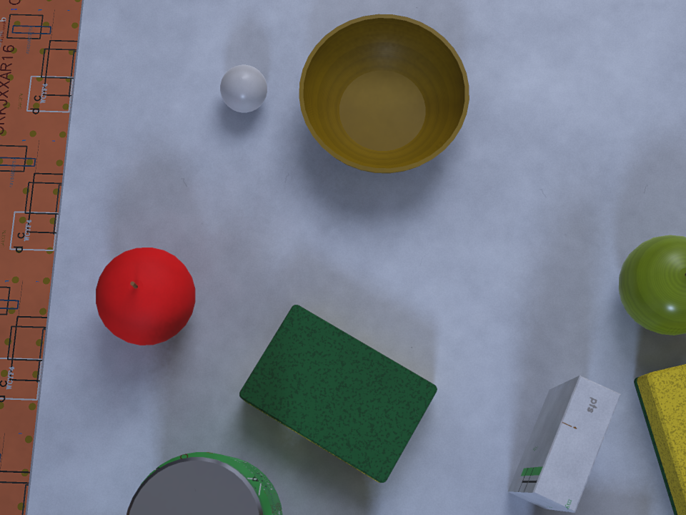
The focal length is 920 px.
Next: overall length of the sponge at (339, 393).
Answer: About 4.3in.
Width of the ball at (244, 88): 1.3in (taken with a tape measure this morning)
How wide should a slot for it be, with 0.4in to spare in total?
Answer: 1.7in.
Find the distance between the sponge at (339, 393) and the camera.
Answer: About 23.9in.
